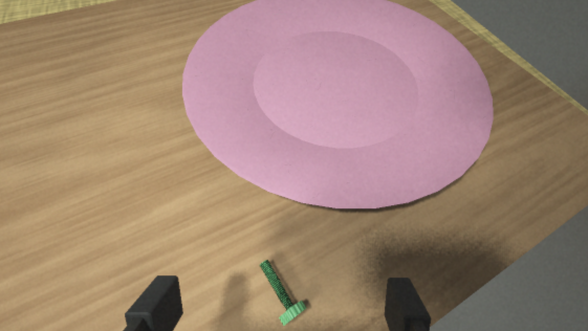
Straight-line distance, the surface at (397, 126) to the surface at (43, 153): 260mm.
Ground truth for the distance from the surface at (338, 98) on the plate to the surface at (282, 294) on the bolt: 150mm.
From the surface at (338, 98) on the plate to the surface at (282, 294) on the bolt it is 150mm.
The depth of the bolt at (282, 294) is 136mm.
